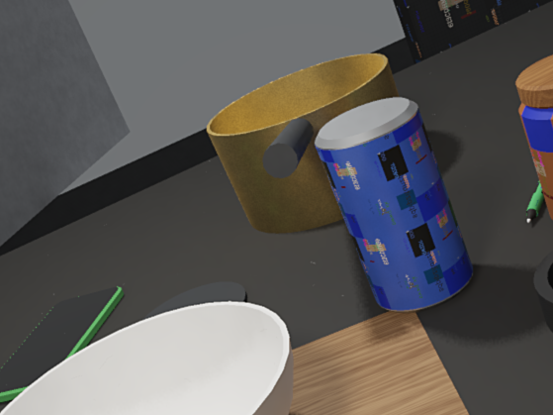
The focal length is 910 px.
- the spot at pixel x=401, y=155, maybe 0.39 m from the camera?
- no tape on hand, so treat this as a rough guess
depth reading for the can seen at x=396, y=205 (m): 0.531
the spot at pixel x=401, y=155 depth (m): 0.523
